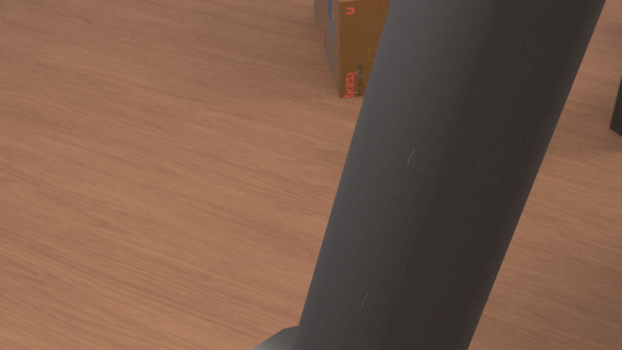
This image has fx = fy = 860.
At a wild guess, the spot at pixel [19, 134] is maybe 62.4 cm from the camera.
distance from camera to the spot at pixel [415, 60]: 24.2 cm
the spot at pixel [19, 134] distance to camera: 75.1 cm
